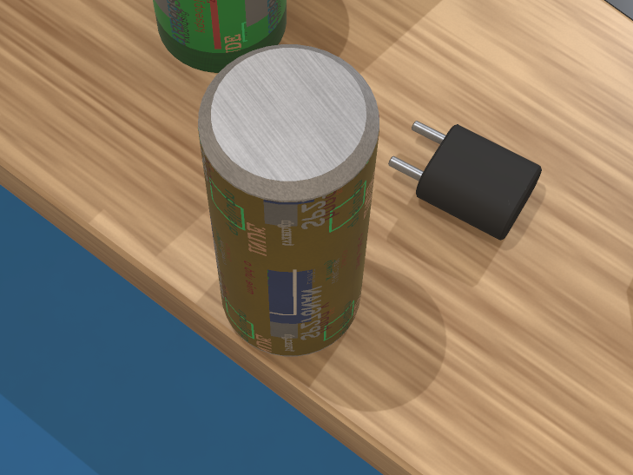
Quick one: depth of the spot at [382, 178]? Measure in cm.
50.9 cm

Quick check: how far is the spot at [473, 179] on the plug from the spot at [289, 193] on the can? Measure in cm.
14.6 cm

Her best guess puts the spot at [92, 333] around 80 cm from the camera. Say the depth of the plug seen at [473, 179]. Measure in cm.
48.6 cm

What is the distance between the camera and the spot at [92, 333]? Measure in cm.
121.6 cm

